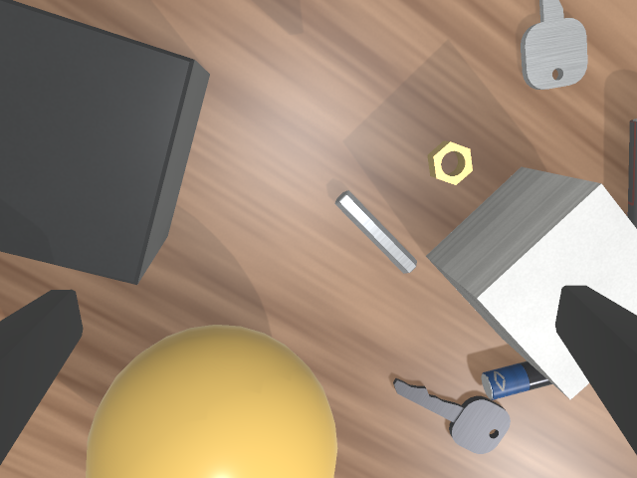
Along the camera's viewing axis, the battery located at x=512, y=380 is 20.4 centimeters out.
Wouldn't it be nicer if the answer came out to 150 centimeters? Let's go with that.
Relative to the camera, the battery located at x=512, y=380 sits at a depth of 20.4 centimeters.
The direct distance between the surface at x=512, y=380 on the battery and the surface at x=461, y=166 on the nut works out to 8.1 centimeters.
